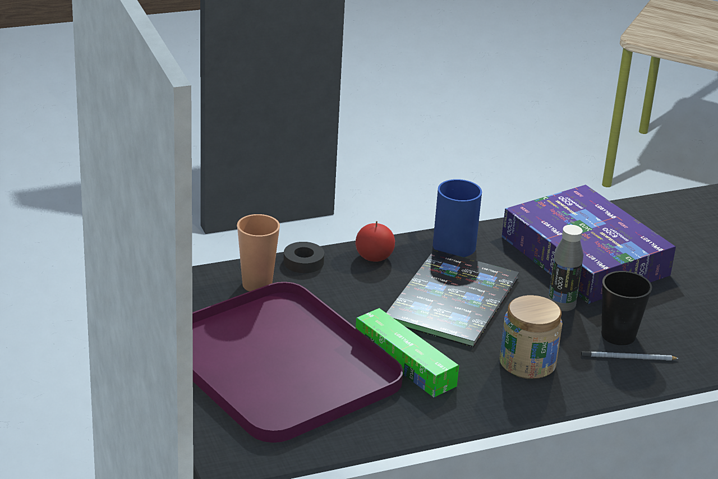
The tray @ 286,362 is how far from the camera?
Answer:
about 2.28 m
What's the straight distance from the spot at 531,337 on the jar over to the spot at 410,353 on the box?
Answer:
about 0.18 m
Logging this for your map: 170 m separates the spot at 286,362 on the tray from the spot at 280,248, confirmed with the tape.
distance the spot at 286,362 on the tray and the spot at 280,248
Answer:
That 170 m doesn't fit this picture. I'd estimate 1.8 m.
